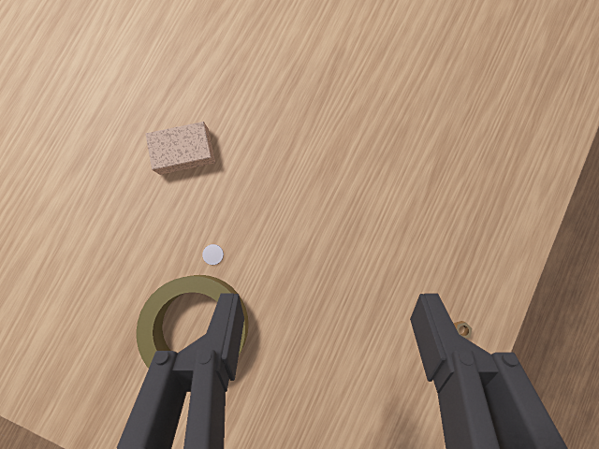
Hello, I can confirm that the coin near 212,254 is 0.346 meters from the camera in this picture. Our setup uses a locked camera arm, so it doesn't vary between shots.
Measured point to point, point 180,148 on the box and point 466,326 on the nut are 0.362 meters apart.
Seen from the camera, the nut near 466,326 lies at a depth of 0.34 meters.
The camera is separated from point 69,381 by 0.331 meters.
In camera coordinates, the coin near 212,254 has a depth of 0.346 meters.
